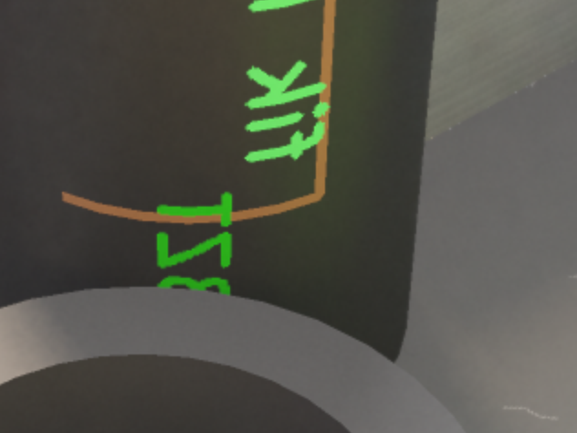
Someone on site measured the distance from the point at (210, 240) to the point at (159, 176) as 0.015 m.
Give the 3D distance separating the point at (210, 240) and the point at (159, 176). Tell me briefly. 0.015 m
